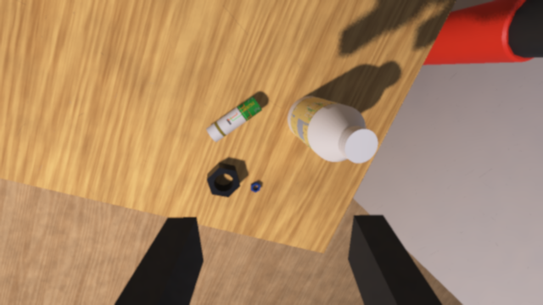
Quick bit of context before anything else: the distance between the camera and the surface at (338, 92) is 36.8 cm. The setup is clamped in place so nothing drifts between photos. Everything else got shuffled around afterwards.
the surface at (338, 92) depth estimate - 36.8 cm
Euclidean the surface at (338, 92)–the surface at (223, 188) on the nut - 22 cm
